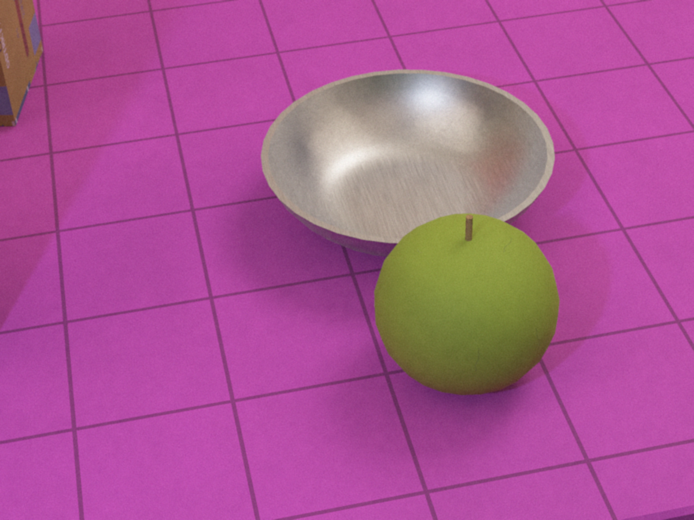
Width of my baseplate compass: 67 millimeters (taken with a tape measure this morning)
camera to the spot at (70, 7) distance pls 731 millimeters.
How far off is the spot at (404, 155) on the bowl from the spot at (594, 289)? 117 millimeters.
